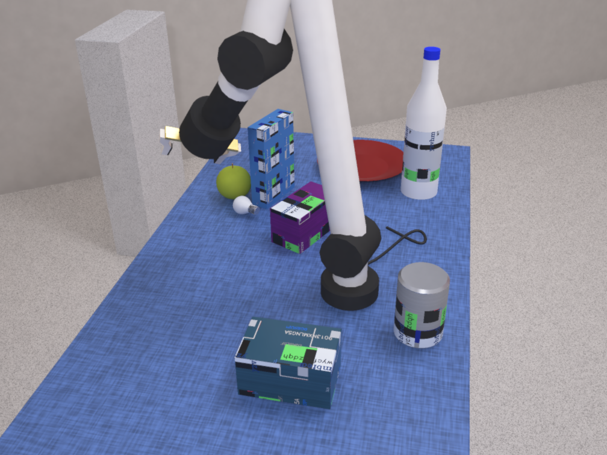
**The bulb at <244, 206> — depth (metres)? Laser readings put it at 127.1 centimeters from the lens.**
1.271

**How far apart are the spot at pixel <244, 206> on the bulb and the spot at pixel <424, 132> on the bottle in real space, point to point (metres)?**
0.375

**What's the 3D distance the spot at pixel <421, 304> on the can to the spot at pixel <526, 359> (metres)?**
1.501

